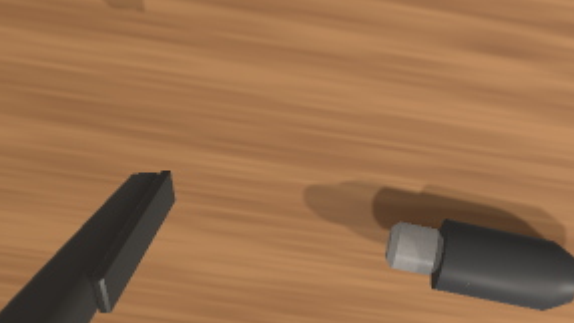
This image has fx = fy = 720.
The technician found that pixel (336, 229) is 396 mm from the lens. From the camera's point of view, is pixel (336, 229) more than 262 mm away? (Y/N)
Y
